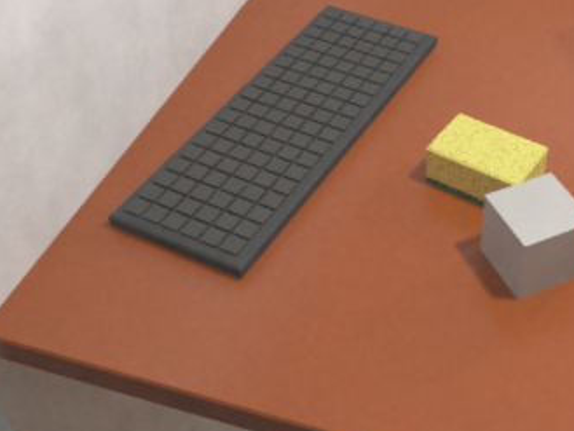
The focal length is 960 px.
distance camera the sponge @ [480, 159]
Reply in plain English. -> Roughly 799 mm.
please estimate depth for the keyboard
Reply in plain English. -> I'd say 850 mm.
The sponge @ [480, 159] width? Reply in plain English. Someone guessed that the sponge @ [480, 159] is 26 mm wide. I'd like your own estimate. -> I'd say 87 mm.
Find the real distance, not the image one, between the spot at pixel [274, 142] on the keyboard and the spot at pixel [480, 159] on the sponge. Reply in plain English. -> 186 mm
